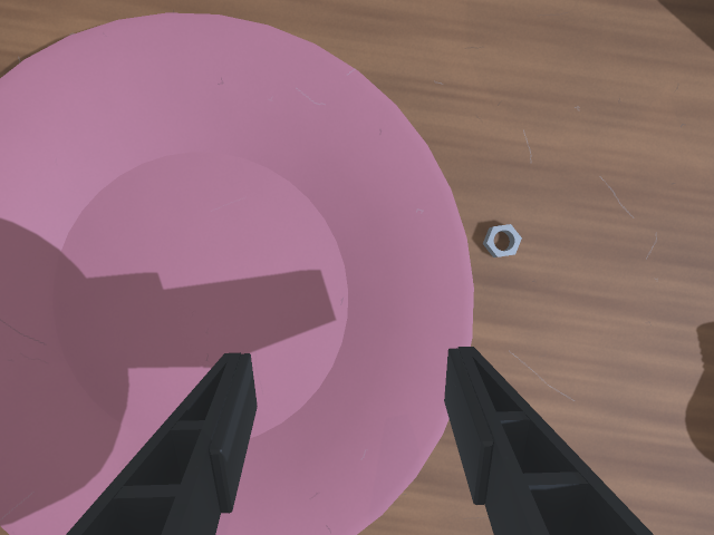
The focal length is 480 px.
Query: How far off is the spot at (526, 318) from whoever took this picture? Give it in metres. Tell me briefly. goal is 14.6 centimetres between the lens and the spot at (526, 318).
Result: Measured from the camera, the spot at (526, 318) is 0.155 m away.
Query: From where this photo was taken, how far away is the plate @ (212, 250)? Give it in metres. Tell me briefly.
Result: The distance from the camera to the plate @ (212, 250) is 0.151 m.
